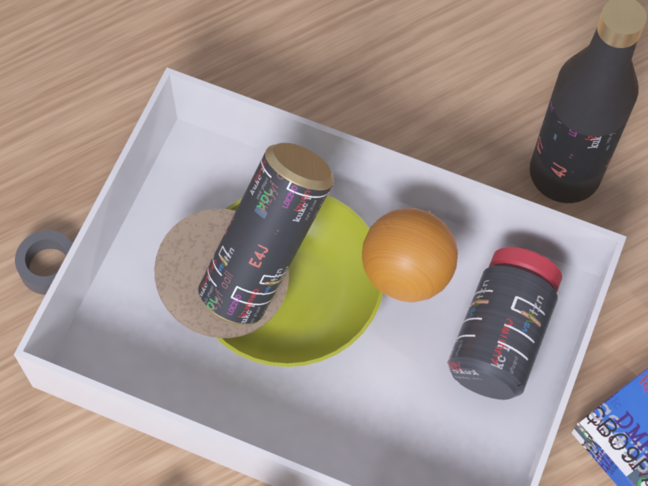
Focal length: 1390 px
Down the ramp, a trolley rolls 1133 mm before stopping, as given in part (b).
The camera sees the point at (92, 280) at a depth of 1101 mm.
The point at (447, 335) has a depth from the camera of 1087 mm.
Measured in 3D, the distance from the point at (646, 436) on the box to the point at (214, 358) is 331 mm.
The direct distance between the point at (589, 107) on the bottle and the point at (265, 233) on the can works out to 251 mm.
